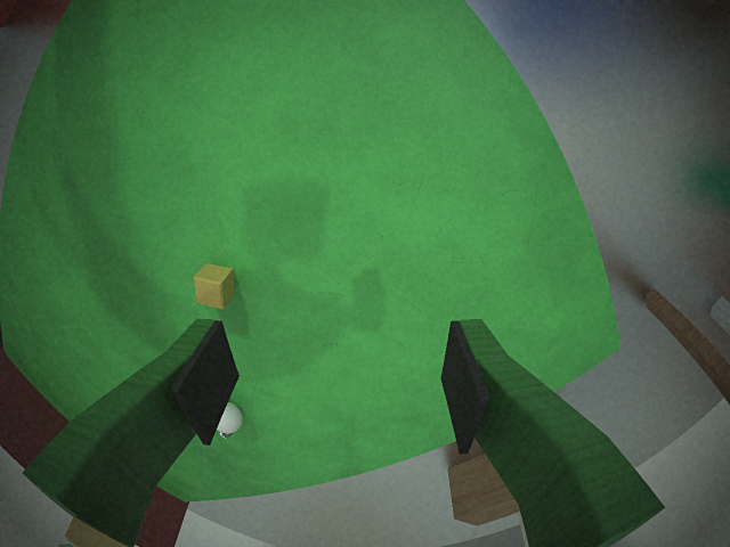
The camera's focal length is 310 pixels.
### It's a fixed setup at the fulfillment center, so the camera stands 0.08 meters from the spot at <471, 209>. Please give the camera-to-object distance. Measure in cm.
8cm.

